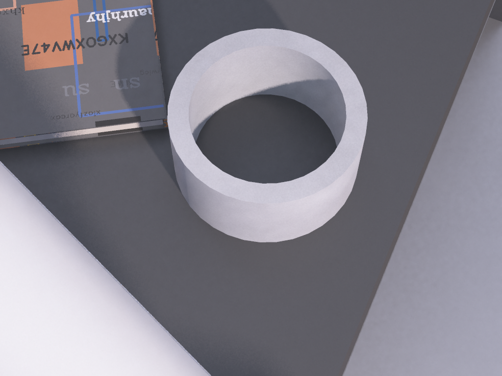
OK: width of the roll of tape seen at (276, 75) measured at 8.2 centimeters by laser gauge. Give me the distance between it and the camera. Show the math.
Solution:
Physical span = 8.2 cm (given)
Endpoints: (169, 135), (364, 135)
Apparent span = 364 - 169 = 195 px
Focal length ≈ 1020 px
Depth = focal length * physical span / apparent span = 1020 * 8.2 / 195 = 42.9 cm
